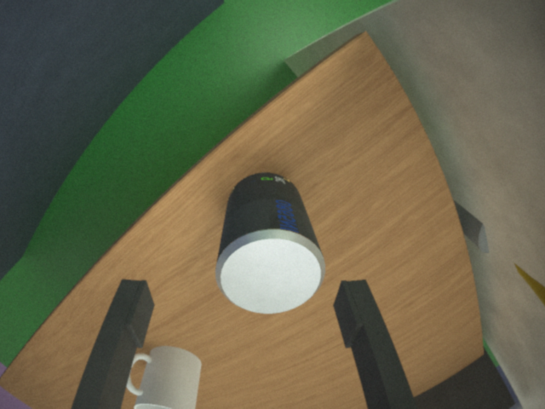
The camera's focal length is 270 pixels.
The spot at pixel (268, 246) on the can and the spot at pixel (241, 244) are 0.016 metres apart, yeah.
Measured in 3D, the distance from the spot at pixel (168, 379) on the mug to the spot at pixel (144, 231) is 0.224 metres.
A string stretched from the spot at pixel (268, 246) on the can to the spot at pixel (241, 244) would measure 0.016 metres.
